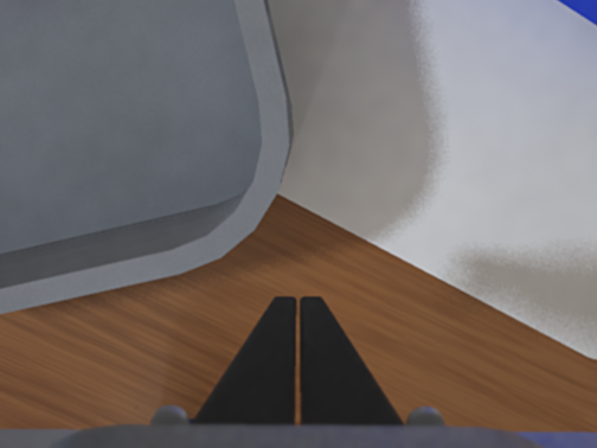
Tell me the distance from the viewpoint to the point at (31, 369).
24.8 centimetres
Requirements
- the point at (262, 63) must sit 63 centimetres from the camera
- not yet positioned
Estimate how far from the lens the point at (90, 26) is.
21.1 centimetres
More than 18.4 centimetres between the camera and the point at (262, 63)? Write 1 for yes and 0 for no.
0
